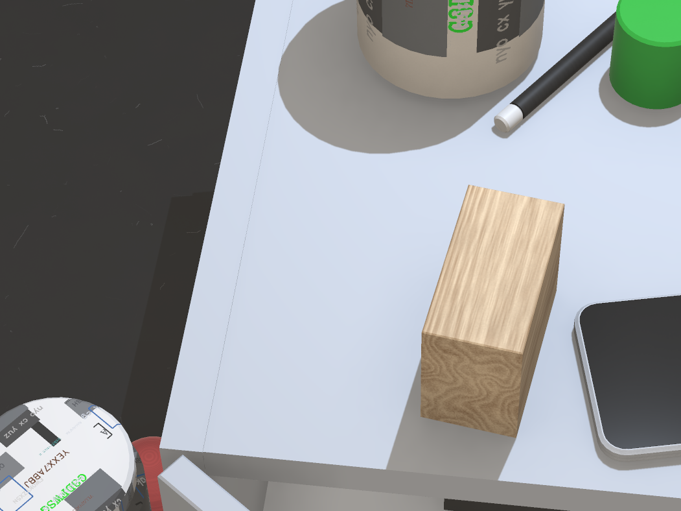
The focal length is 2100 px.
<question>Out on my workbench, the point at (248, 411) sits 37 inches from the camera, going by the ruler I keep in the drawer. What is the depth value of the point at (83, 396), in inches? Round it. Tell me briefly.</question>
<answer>It's 49 inches away.</answer>
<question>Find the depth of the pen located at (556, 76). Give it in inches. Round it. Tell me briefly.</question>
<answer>41 inches.</answer>
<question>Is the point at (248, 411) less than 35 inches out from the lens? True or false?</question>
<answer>False.</answer>
